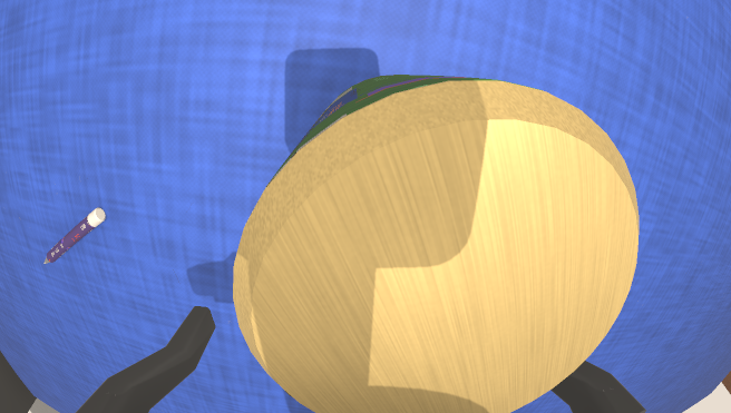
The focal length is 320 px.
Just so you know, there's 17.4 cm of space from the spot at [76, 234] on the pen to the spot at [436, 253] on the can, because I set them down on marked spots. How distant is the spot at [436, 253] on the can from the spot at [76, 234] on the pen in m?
0.174 m
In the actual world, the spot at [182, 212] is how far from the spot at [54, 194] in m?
roughly 0.09 m
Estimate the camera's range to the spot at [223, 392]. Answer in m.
roughly 0.171 m
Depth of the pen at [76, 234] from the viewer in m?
roughly 0.112 m
